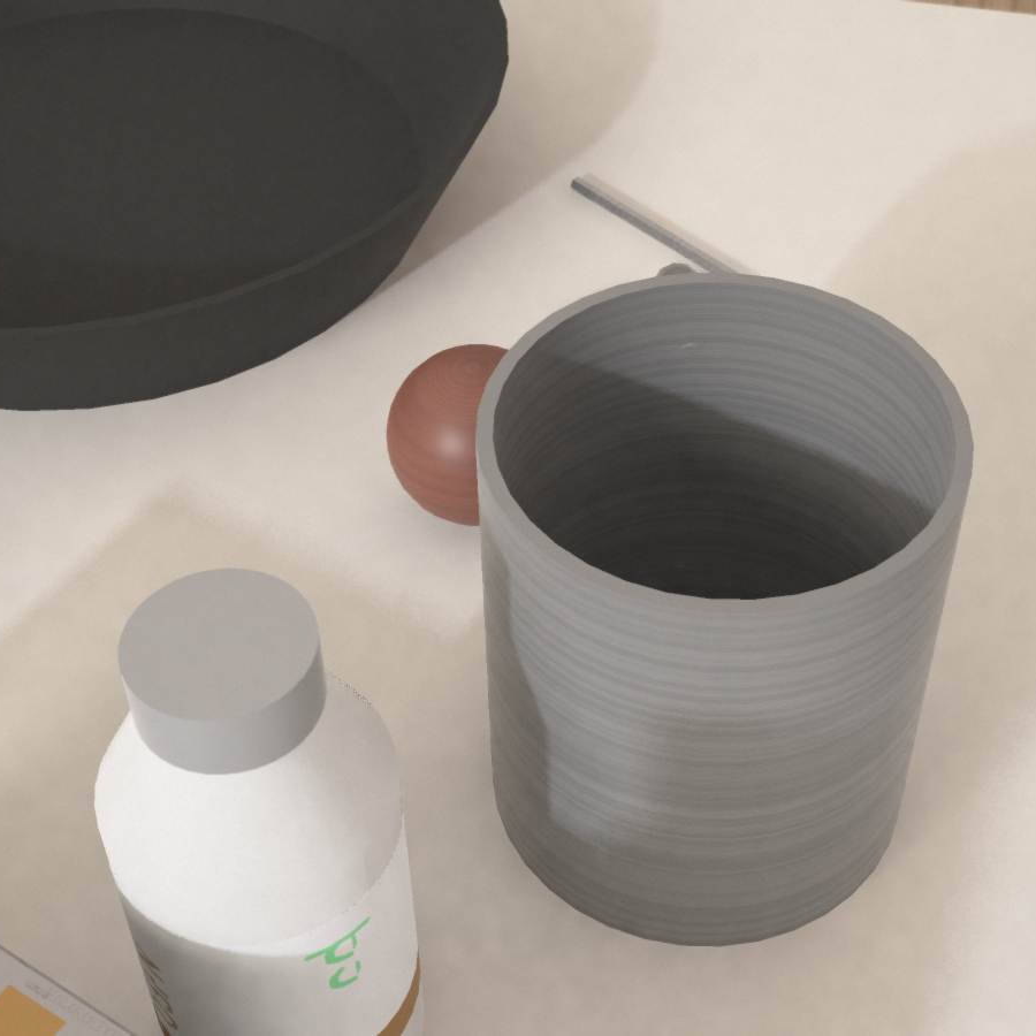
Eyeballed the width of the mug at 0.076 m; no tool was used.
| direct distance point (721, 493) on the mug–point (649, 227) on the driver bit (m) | 0.151 |
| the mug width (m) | 0.083 |
